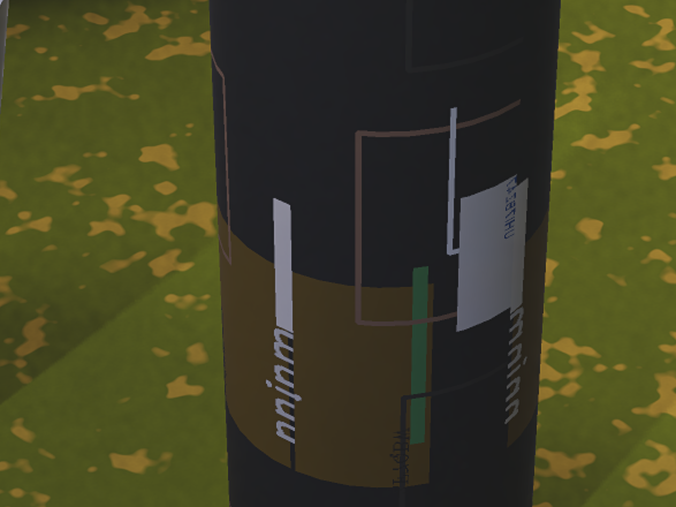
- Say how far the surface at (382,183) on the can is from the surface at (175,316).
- 13.3 centimeters
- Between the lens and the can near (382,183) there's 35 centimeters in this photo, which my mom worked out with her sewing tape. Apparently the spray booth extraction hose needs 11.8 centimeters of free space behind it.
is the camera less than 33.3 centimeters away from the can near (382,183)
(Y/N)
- N
